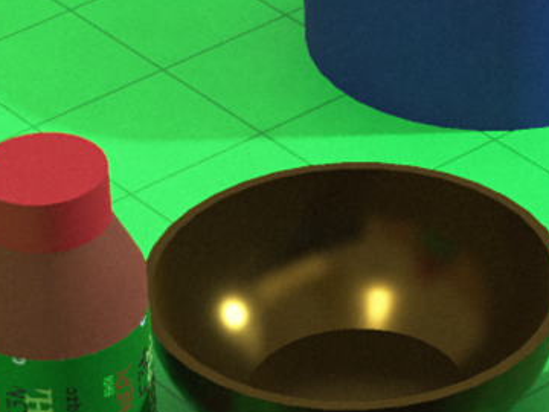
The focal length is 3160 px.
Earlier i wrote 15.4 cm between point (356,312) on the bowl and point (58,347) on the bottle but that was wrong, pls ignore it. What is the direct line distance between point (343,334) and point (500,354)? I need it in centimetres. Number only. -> 4.4
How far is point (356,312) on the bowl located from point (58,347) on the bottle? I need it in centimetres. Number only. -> 11.8
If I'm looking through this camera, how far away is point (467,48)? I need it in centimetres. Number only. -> 87
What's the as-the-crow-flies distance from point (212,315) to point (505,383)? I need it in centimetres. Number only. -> 9.2
